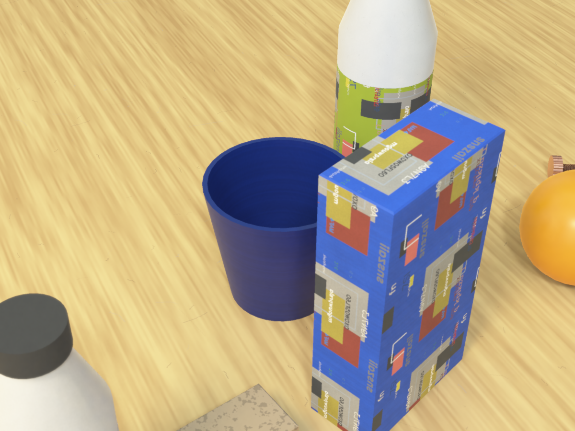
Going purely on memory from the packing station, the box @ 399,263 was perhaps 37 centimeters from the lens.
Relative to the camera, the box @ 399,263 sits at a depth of 39.5 centimeters.
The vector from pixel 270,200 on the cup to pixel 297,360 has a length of 10.8 centimeters.
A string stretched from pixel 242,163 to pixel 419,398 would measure 17.5 centimeters.
